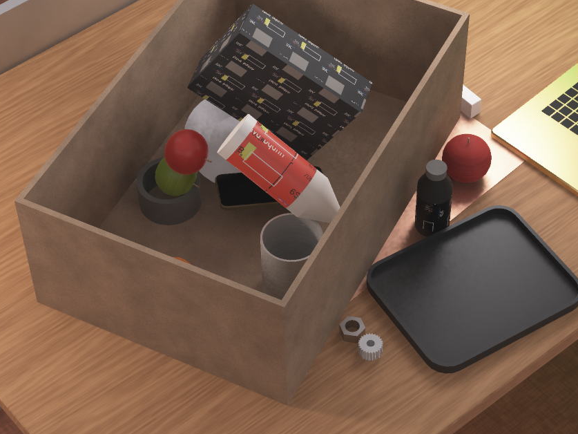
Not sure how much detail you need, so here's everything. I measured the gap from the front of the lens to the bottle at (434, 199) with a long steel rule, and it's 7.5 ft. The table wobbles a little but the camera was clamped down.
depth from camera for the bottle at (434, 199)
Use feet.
7.5 ft
